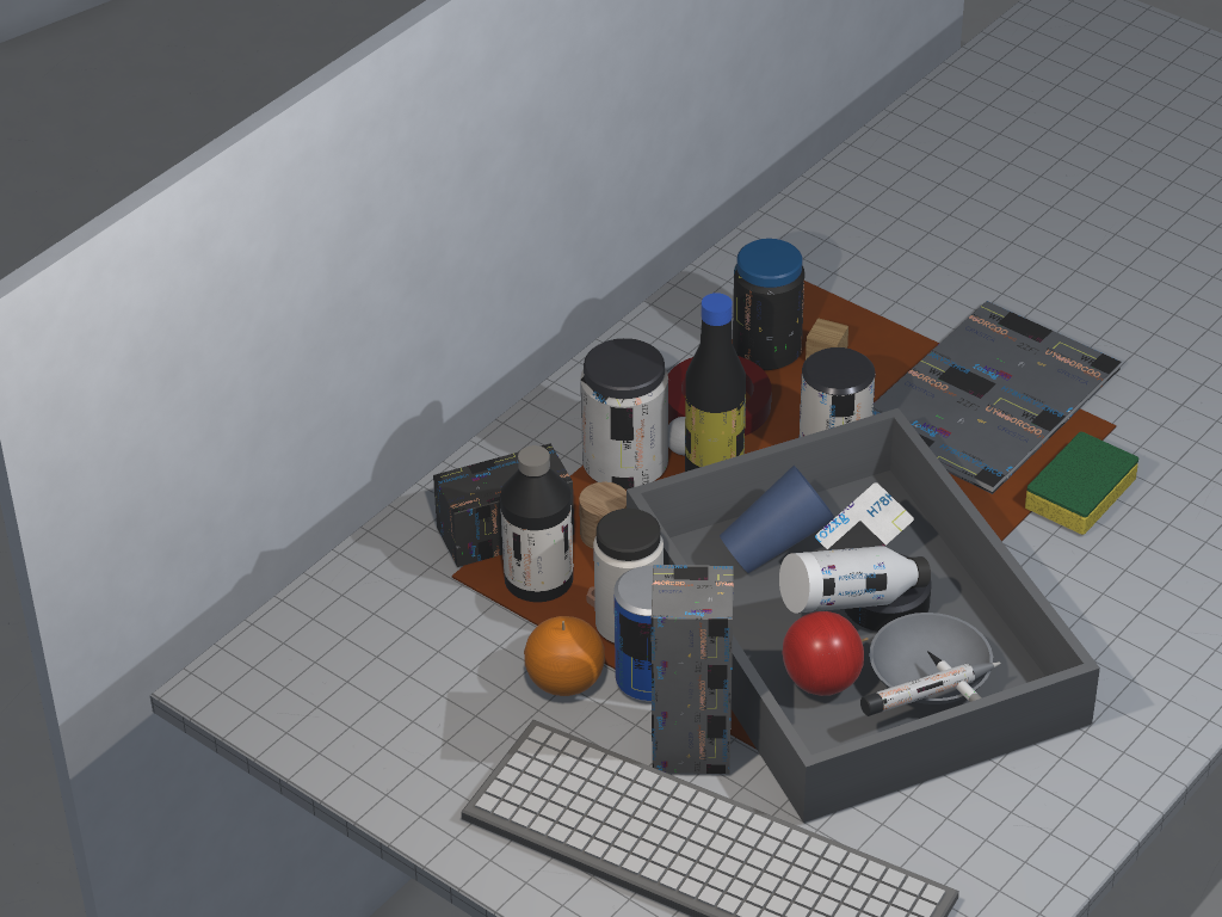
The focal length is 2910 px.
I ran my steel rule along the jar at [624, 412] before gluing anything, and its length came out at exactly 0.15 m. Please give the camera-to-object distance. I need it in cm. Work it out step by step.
Physical size = 15.0 cm (from the question)
Edge pixels: (624, 338), (624, 487)
Apparent size = 487 - 338 = 149 px
Distance = focal length * physical size / apparent size = 2910 * 15.0 / 149 = 293.0 cm
